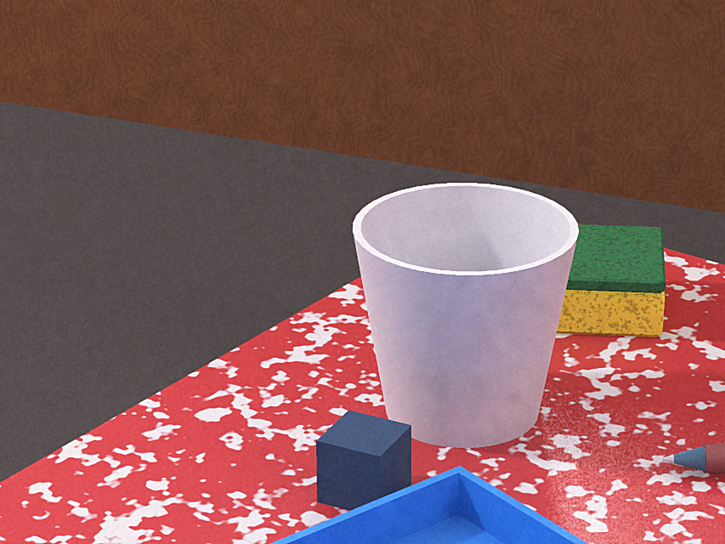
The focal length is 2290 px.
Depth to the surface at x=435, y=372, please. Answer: 0.877 m
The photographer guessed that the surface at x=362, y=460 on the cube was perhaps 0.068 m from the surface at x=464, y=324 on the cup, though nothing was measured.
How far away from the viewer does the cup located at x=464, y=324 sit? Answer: 0.861 m
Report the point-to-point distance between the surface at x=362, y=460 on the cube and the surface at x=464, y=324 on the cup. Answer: 0.066 m
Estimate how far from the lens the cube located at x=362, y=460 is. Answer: 0.84 m
